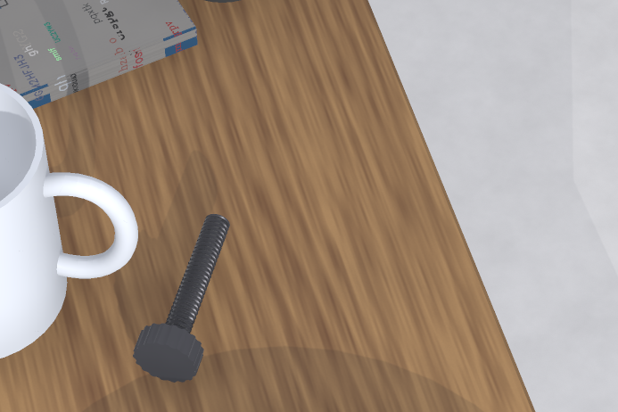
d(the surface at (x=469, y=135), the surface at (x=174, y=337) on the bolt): 1.319 m
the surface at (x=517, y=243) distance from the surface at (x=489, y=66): 0.247 m
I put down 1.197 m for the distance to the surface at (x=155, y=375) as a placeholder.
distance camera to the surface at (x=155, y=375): 0.855 m
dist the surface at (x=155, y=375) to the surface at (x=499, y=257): 1.201 m
